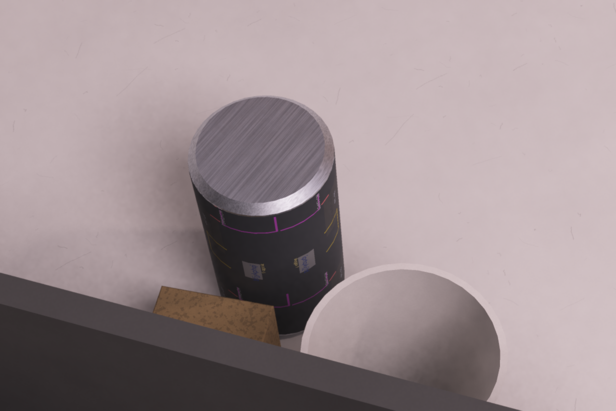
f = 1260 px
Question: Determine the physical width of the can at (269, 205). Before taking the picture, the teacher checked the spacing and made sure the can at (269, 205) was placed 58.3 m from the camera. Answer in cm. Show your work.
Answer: 58.3 m can't be right, so I'll go by the picture.
Depth ~ 58.3 cm
Edge pixels: (203, 226), (339, 204)
Apparent span = sqrt((339 - 203)**2 + (226 - 204)**2) = 138 px
Real span = depth * apparent span / focal length = 58.3 * 138 / 1260 = 6.4 cm
